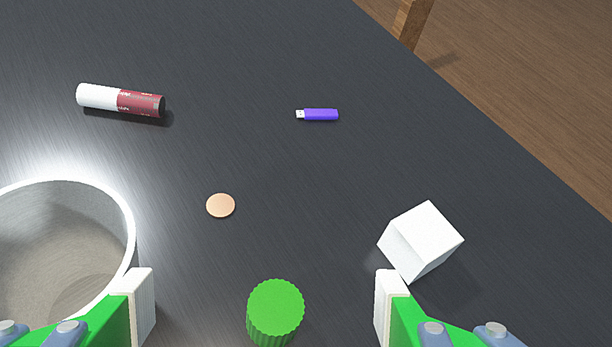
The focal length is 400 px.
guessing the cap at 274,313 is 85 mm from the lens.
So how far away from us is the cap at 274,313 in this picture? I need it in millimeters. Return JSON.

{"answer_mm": 225}

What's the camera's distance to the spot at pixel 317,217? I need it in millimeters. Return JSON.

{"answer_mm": 299}

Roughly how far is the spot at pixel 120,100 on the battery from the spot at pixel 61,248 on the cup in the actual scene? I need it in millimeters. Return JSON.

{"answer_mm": 141}

